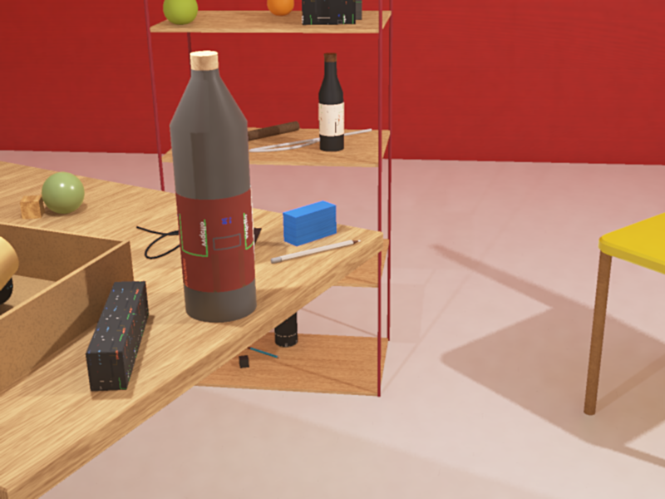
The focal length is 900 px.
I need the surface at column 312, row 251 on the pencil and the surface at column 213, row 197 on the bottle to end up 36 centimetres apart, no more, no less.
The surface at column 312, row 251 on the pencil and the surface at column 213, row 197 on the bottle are 27.8 centimetres apart.
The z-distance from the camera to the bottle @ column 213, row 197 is 101.7 centimetres.
